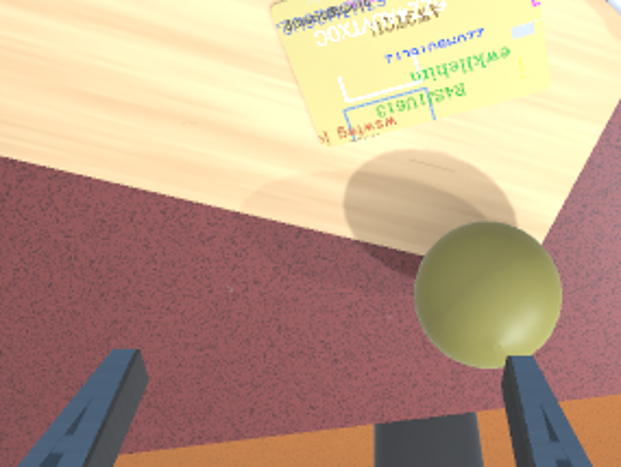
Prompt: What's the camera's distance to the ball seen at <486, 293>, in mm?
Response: Roughly 206 millimetres.

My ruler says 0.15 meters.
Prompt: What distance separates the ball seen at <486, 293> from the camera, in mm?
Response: 150 millimetres.

